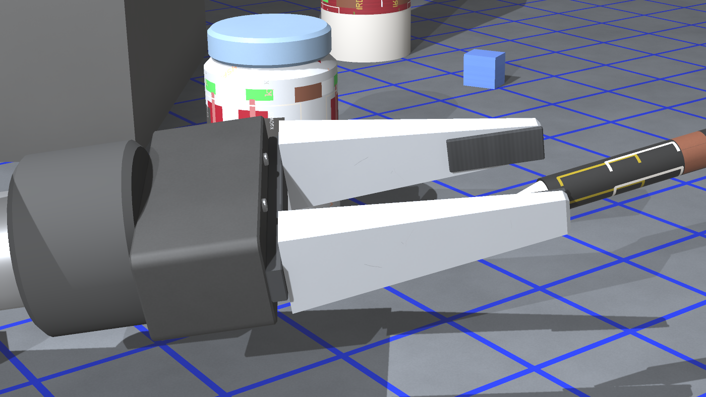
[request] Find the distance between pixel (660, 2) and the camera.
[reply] Approx. 122.5 cm.
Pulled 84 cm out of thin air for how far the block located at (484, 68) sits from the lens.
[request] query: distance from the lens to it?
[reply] Approx. 92.3 cm.
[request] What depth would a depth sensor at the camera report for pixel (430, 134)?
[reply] Approx. 48.4 cm.
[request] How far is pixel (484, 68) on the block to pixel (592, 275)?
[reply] Approx. 35.5 cm.
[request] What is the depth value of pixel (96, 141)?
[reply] Approx. 76.9 cm.
